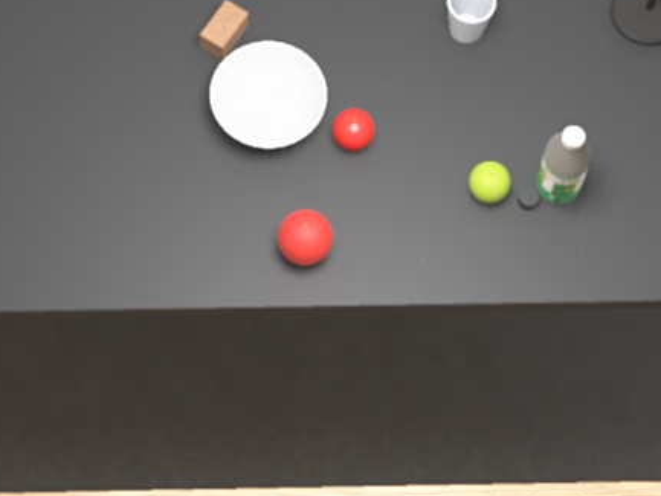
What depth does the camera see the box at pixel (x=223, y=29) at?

361 cm

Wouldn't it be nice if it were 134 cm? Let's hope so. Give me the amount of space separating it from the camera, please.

361 cm

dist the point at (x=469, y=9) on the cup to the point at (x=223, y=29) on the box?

37 cm

